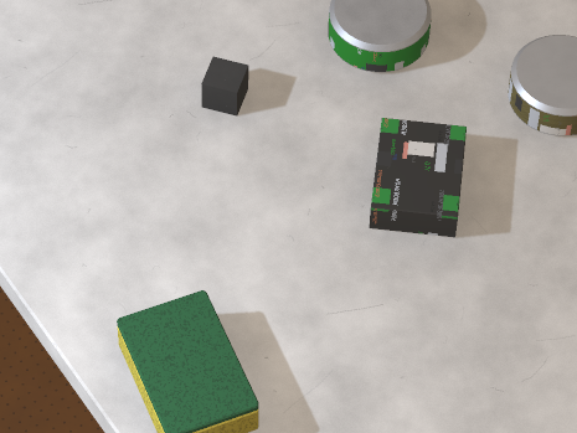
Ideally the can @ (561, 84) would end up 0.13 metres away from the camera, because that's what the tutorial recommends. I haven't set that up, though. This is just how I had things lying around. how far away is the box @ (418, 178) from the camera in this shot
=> Maybe 1.82 metres.
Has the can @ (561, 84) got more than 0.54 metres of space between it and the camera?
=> Yep
